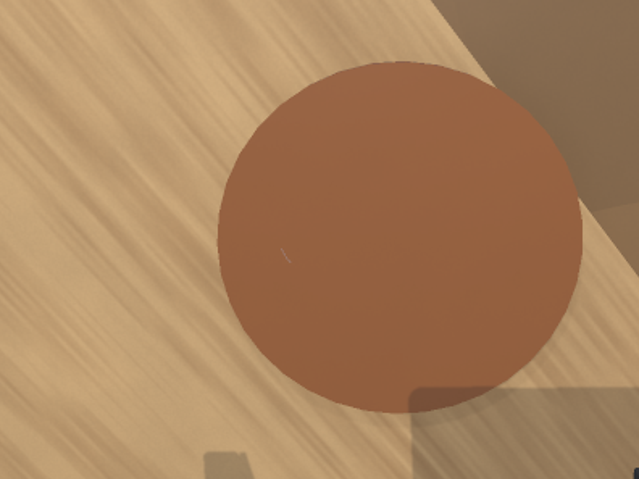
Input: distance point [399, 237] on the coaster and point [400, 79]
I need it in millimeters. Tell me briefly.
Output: approx 41 millimetres
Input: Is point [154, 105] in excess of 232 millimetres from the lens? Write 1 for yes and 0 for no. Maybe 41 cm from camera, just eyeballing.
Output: 0
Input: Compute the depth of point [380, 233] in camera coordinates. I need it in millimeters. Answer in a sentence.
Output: It's 195 millimetres away.
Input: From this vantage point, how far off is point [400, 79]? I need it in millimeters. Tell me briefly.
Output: Approximately 184 millimetres.
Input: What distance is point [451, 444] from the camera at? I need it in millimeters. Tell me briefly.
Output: Close to 215 millimetres.
